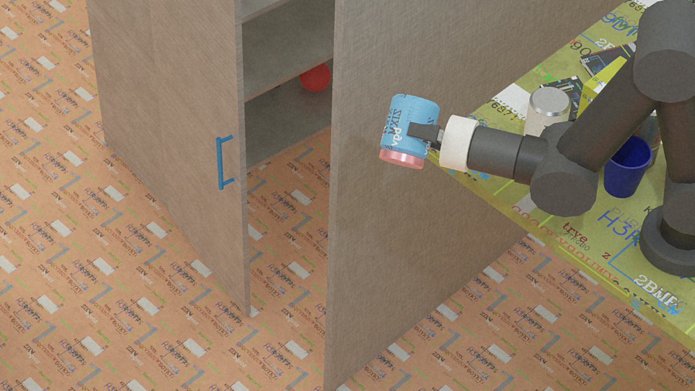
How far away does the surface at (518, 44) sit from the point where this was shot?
2.9 meters
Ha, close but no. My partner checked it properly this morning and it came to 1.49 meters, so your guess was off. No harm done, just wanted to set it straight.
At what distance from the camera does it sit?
1.49 meters
